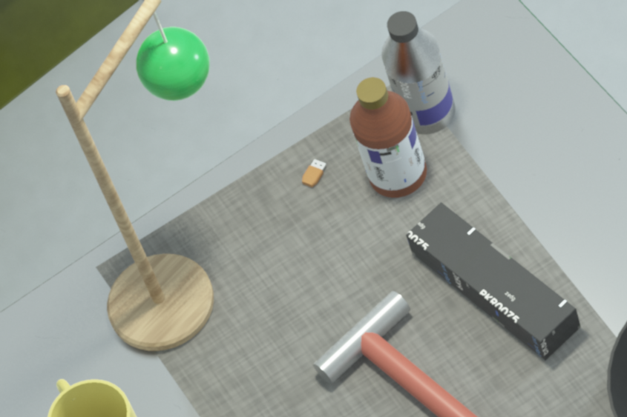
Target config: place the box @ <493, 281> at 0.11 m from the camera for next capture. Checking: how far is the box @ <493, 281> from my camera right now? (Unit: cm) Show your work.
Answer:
Physical span ≈ 5.8 cm
Edges: (475, 303), (511, 258)
Span in the image = √((511 − 475)² + (303 − 258)²) = 58 px
Focal length ≈ 3300 px
Depth = focal length × physical span ÷ span in the image = 3300 × 5.8 ÷ 58 = 330.0 cm
